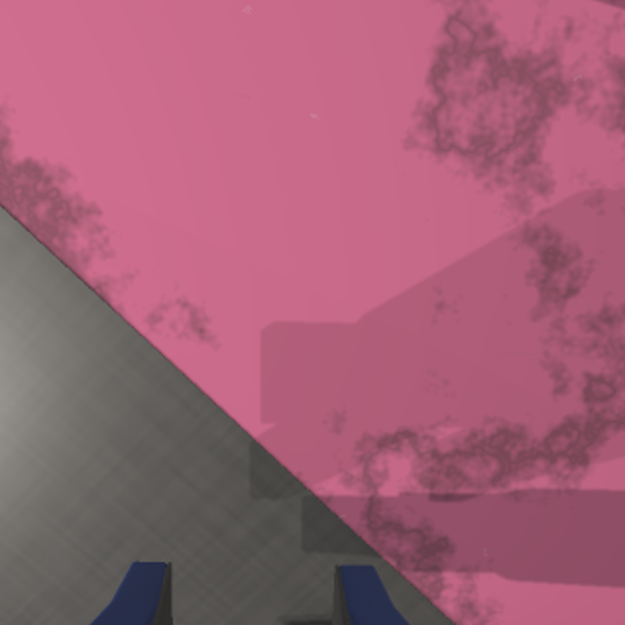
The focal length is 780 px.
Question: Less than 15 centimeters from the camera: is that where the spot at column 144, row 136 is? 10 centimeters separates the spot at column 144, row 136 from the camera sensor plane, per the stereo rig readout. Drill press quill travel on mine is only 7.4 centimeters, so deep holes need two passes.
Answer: Yes

